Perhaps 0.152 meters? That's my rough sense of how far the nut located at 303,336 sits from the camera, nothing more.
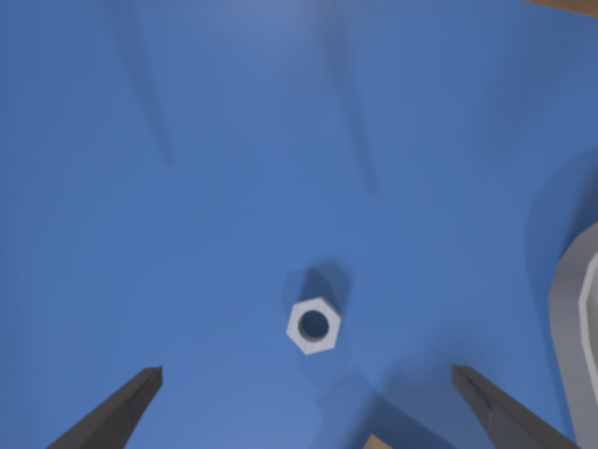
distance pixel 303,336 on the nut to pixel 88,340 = 0.134 meters
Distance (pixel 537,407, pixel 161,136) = 0.256 meters
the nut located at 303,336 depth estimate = 0.198 meters
